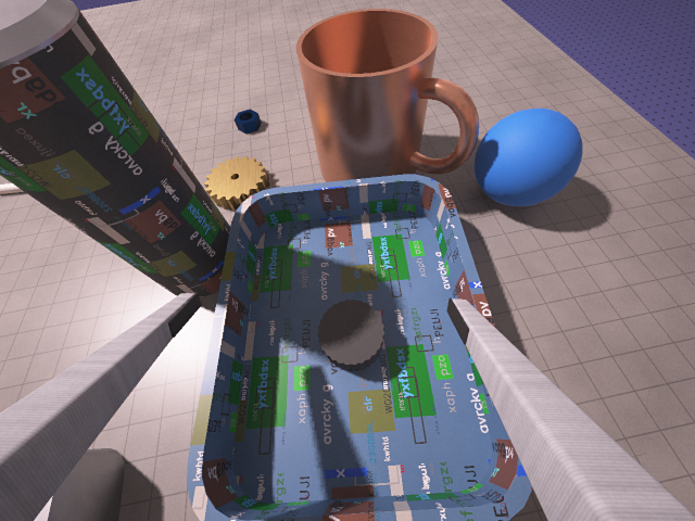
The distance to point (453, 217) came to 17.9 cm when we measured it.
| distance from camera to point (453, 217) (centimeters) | 17.9 |
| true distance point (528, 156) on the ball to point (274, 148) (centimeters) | 21.4 |
